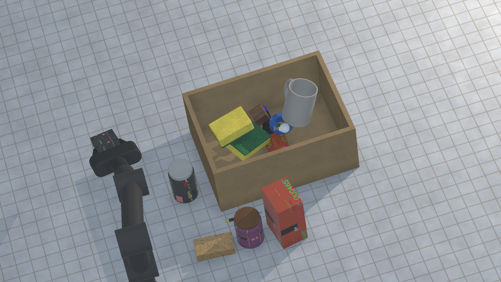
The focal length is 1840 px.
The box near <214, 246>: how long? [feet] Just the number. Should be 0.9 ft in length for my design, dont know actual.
0.3
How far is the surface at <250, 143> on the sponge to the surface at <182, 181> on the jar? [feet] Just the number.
0.7
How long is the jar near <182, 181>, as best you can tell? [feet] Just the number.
0.4
